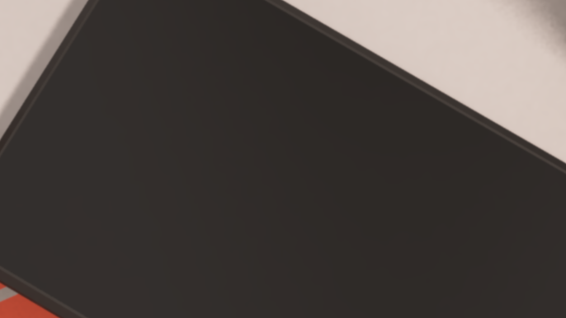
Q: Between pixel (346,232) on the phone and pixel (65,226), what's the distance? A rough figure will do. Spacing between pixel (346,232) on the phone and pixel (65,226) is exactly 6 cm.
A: 6 cm
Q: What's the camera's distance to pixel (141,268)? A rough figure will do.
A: about 73 cm
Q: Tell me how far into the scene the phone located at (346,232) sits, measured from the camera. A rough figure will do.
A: about 73 cm
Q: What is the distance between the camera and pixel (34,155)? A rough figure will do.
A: about 73 cm
